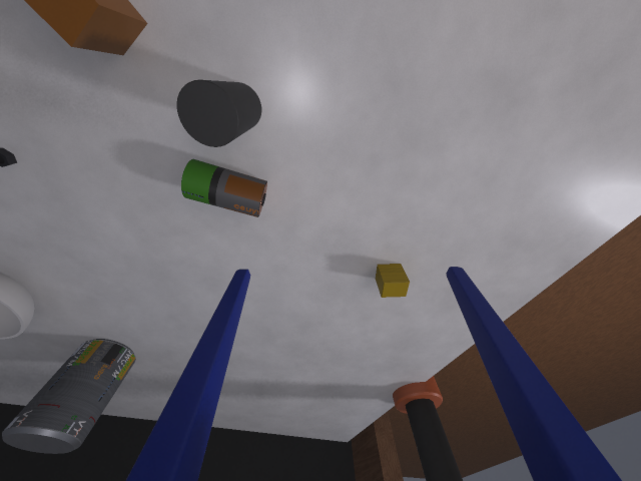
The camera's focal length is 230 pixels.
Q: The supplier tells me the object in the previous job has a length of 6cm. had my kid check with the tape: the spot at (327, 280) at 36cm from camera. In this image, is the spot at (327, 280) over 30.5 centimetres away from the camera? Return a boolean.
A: True
